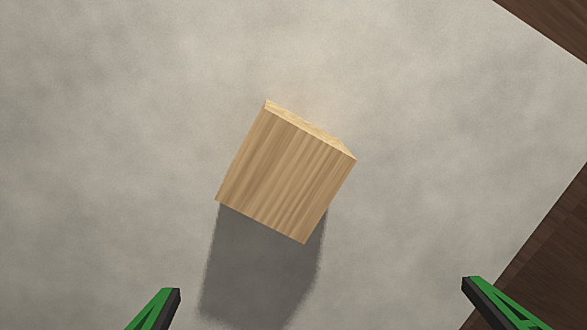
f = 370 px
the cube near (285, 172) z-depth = 21 centimeters
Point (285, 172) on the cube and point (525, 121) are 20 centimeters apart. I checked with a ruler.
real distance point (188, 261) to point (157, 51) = 17 centimeters
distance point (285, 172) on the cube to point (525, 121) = 20 centimeters
